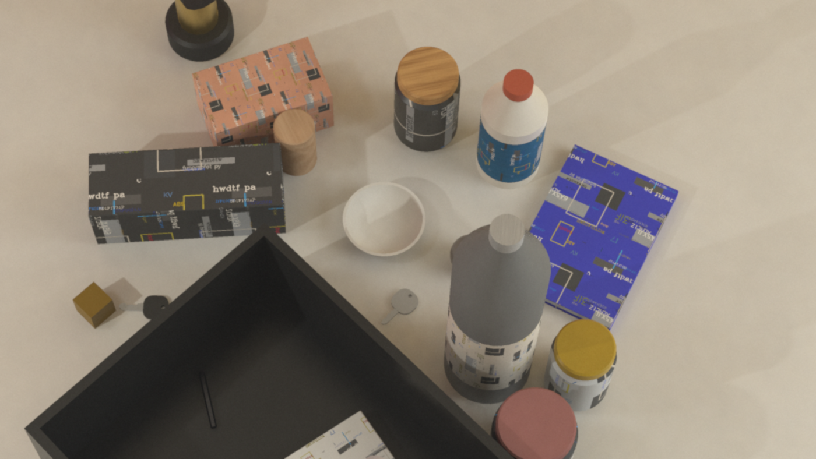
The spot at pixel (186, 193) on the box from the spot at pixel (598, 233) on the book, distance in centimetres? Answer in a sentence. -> The vector from the spot at pixel (186, 193) on the box to the spot at pixel (598, 233) on the book has a length of 43 centimetres.
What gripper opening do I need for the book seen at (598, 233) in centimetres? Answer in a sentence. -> The width across the book seen at (598, 233) works out to 12 centimetres.
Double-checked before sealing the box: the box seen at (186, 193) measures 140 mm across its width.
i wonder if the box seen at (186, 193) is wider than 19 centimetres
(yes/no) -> No.
